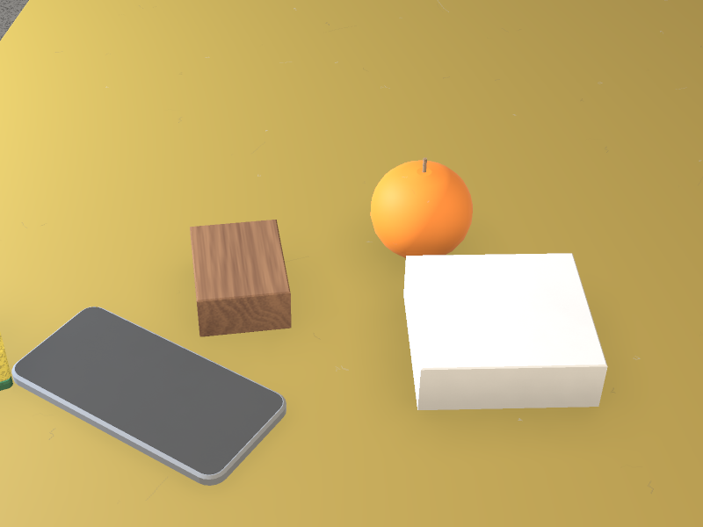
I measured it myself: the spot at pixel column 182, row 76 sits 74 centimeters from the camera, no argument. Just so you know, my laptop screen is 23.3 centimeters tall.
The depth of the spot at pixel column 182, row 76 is 74 centimeters.
